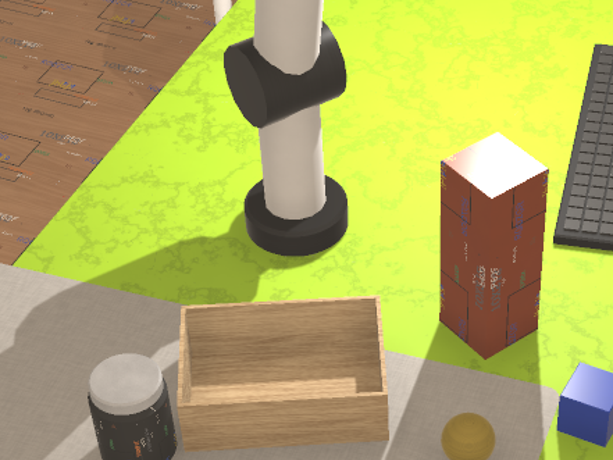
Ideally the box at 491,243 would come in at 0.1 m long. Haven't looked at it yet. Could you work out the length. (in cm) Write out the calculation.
Distance ≈ 150.7 cm
Edges: (492, 355), (495, 134)
Apparent span = sqrt((495 - 492)^2 + (355 - 134)^2) = 221 px
Focal length ≈ 1580 px
Physical span = distance * apparent span / focal length = 150.7 * 221 / 1580 = 21.1 cm
